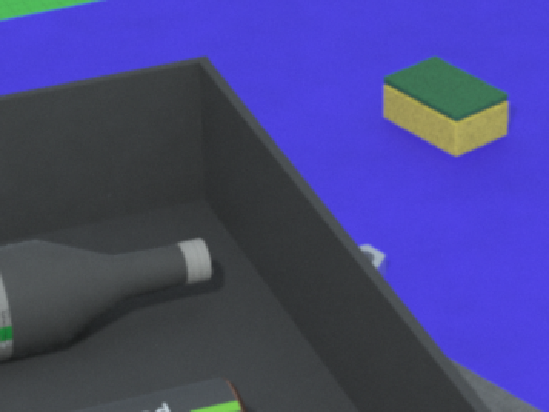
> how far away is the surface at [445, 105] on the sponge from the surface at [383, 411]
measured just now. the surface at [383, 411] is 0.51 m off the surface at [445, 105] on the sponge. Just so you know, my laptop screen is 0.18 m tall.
0.51 m
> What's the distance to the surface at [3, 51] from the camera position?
2.82 m
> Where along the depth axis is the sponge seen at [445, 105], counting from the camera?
2.61 m
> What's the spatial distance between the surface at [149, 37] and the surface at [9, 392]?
0.67 m
